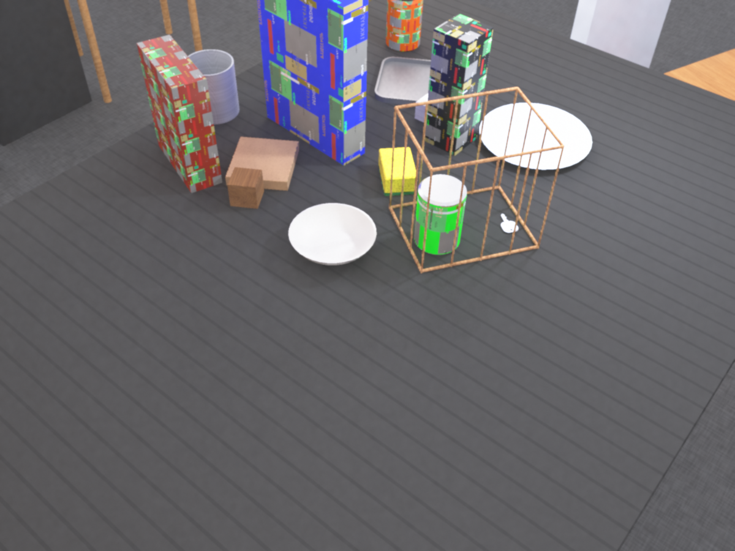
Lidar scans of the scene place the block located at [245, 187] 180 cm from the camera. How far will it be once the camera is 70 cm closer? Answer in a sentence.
That would be 110 cm.
